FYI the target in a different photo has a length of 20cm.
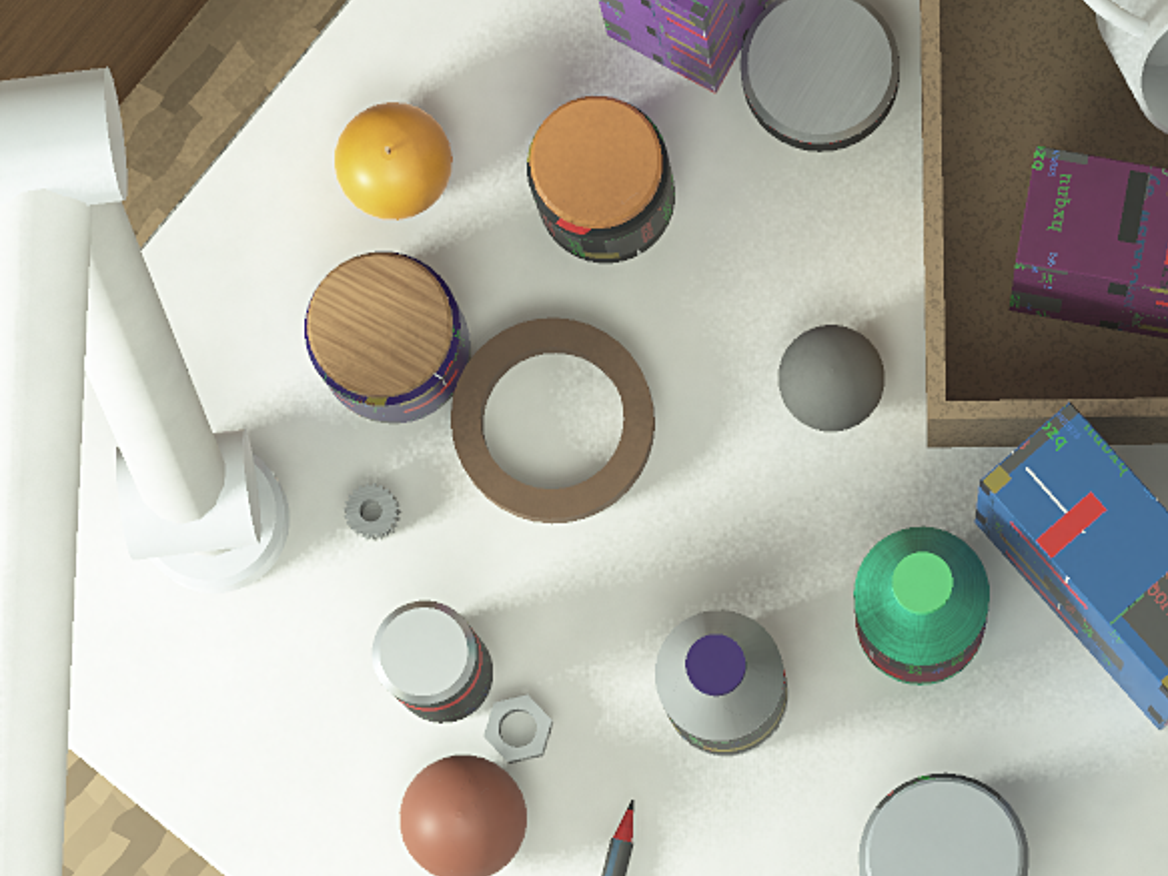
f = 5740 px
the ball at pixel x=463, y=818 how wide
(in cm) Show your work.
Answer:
Depth ≈ 298.0 cm
Edges: (418, 863), (507, 774)
Apparent size = √((507 − 418)² + (863 − 774)²) = 126 px
Real size = depth × apparent size ÷ focal length = 298.0 × 126 ÷ 5740 = 6.5 cm
